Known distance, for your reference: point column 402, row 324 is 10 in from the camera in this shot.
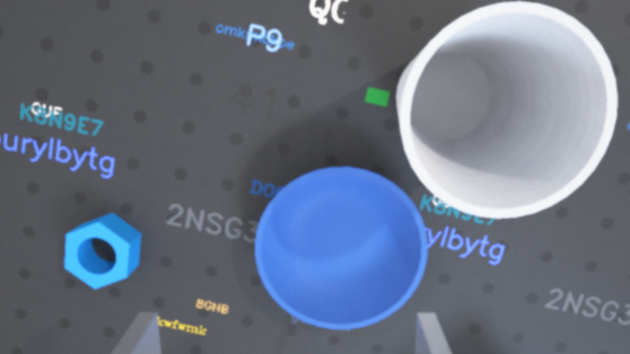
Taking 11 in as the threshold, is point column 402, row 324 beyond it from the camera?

no

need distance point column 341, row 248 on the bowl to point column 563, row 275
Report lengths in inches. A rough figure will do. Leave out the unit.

4

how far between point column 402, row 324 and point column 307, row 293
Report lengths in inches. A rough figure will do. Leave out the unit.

2

